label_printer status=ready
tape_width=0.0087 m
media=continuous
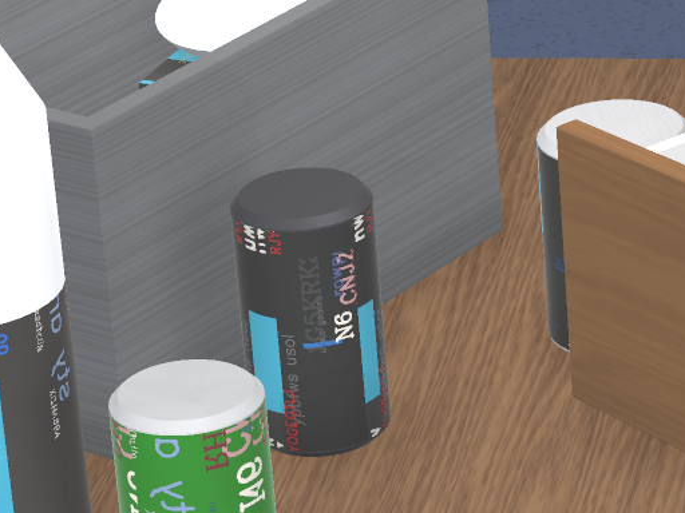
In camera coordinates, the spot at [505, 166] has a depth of 2.4 m.
